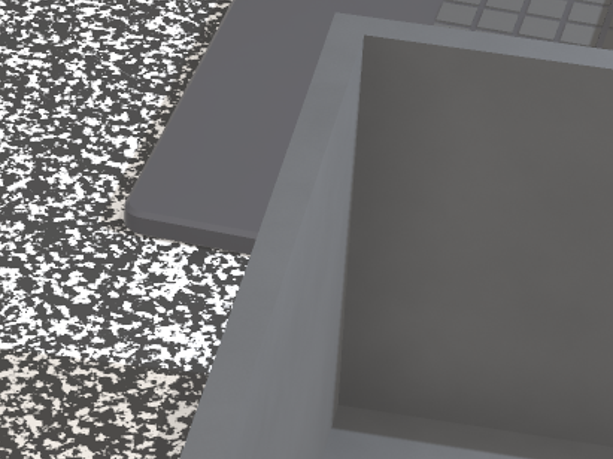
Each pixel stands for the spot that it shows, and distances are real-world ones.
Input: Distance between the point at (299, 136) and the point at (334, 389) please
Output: 16.1 cm
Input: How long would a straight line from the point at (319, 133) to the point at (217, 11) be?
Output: 39.8 cm
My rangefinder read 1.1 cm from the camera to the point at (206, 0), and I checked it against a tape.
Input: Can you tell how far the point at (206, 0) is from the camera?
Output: I think there's been a mix-up: it looks like 148.4 cm, not 1.1 cm.
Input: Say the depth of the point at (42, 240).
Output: 132.1 cm
